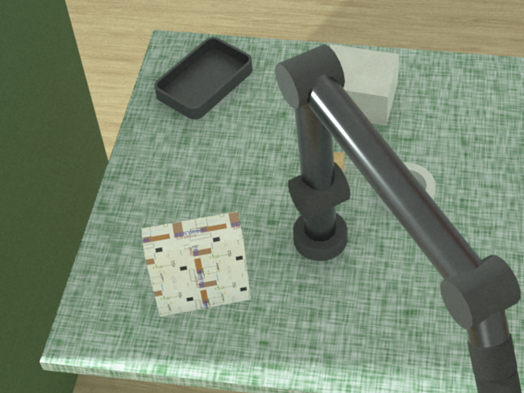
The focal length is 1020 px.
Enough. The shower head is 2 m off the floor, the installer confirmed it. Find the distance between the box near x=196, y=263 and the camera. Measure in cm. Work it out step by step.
Real size: about 15.7 cm
Edge pixels: (149, 272), (244, 255)
Size in the image = sqrt((244 - 149)^2 + (272 - 255)^2) = 97 px
Distance from the camera = focal length * real size / size in the image = 1020 * 15.7 / 97 = 165.1 cm
